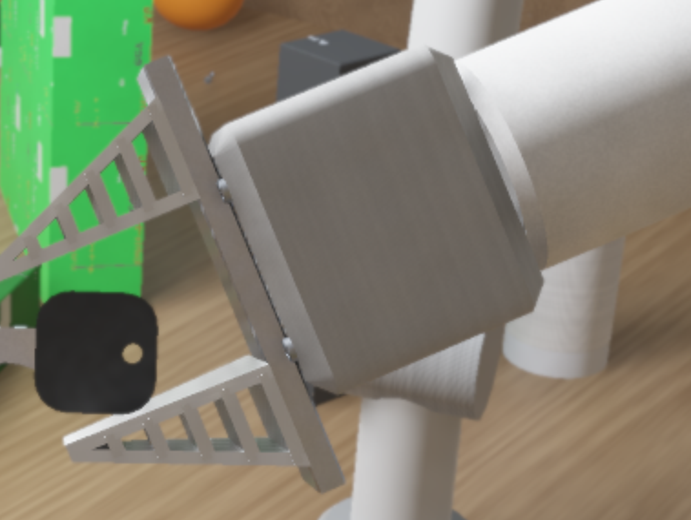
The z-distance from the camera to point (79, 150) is 1050 millimetres.
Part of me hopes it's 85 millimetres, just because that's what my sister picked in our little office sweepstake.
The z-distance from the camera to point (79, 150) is 1050 millimetres.
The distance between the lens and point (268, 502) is 917 millimetres.
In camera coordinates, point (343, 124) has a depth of 386 millimetres.
